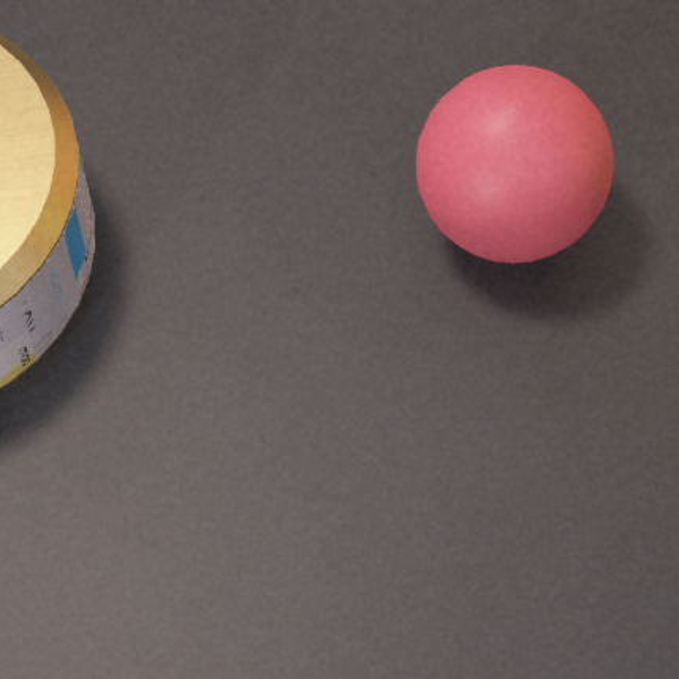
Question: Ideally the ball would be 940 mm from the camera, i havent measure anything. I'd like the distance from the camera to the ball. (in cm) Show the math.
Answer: Physical size ≈ 3.9 cm
Edge pixels: (417, 163), (613, 163)
Size in pixels = 613 - 417 = 196 px
Focal length ≈ 2080 px
Depth = focal length * physical size / size in pixels = 2080 * 3.9 / 196 = 41.4 cm
